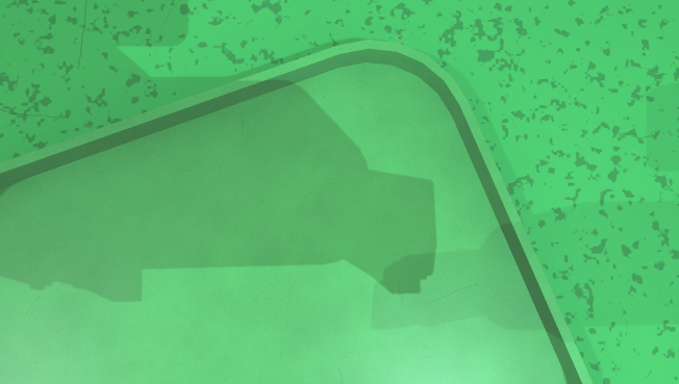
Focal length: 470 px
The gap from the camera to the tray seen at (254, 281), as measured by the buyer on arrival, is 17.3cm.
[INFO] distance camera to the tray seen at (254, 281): 17.3cm
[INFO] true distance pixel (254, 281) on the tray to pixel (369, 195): 5.3cm
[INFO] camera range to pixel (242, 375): 16.7cm
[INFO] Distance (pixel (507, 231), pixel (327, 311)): 7.3cm
